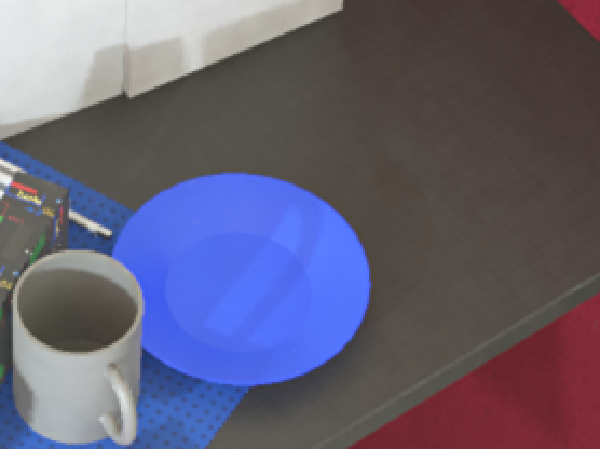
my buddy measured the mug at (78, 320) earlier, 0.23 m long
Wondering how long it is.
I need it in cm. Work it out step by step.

Real span: about 23.0 cm (as stated)
So the length is 23.0 cm.
